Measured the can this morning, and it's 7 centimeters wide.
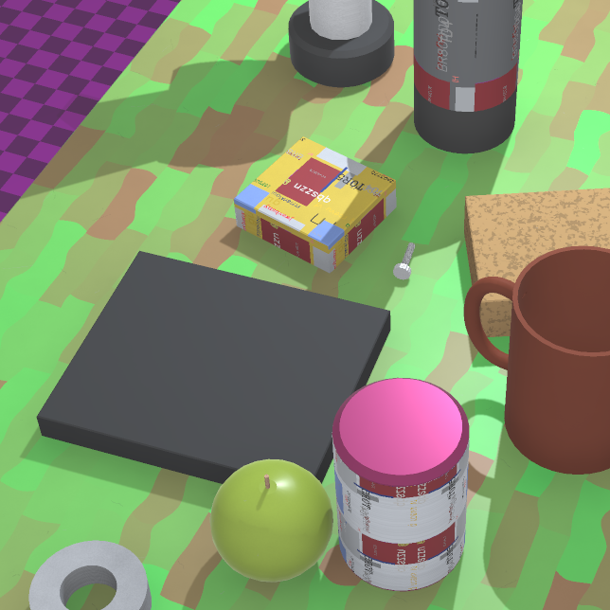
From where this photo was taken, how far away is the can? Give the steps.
Real size = 7.0 cm (as stated)
Edges: (335, 484), (467, 484)
Size in pixels = 467 - 335 = 132 px
Focal length ≈ 1550 px
Distance from the camera = focal length * real size / size in pixels = 1550 * 7.0 / 132 = 82.2 cm
